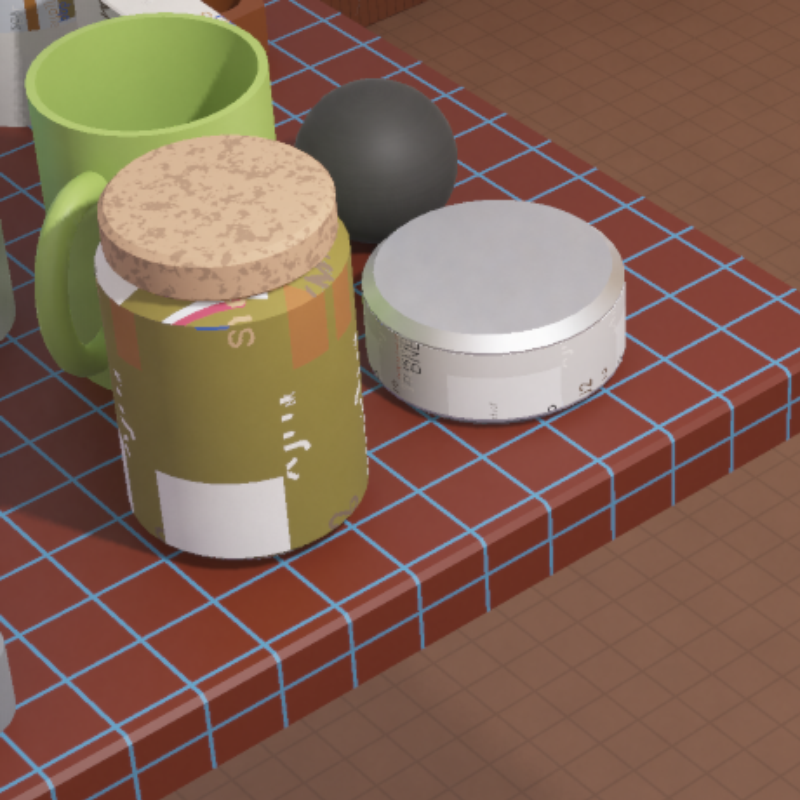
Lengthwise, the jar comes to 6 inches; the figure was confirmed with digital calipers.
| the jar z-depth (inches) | 38 |
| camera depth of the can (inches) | 42 |
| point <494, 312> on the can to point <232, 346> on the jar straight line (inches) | 6 |
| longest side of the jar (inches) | 6 |
